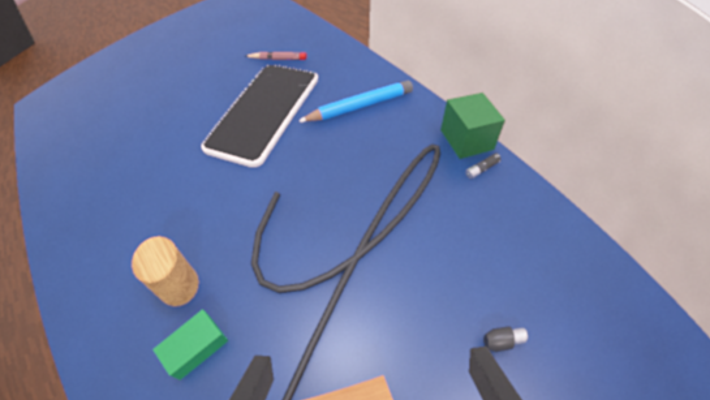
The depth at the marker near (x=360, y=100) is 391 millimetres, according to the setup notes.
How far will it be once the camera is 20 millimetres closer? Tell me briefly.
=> It works out to 371 millimetres.
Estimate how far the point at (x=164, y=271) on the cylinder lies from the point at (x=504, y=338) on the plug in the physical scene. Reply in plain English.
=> Straight-line distance, the point at (x=504, y=338) on the plug to the point at (x=164, y=271) on the cylinder: 235 millimetres.
